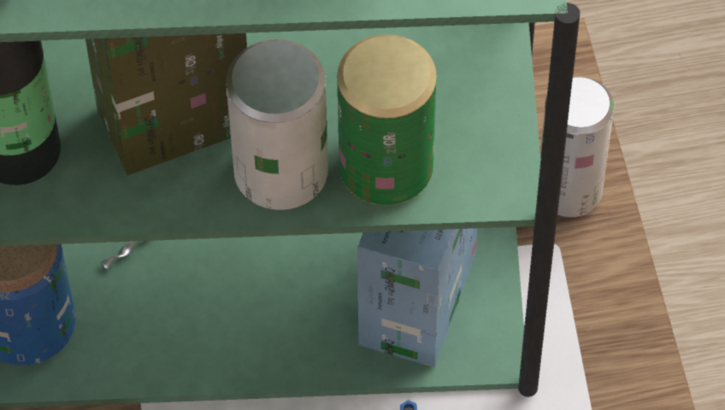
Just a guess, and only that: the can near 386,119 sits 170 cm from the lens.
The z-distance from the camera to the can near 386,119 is 178 cm.
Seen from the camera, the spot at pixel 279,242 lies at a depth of 215 cm.
